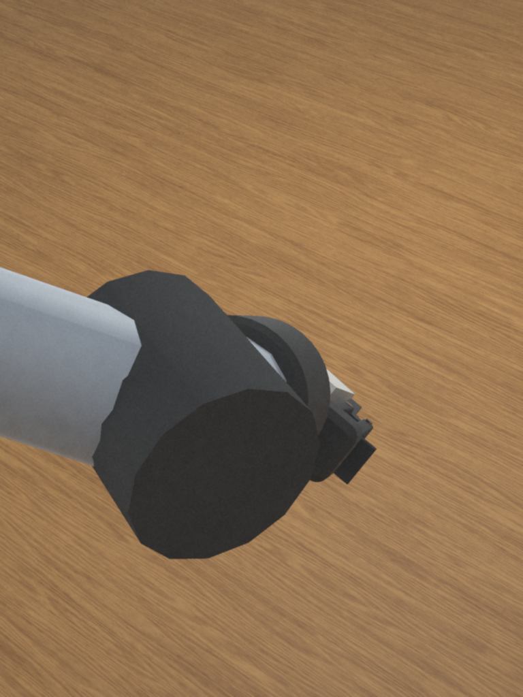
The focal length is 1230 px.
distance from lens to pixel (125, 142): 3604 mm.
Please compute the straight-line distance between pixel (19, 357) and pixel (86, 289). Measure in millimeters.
2520 mm

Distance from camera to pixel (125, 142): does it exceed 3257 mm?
yes

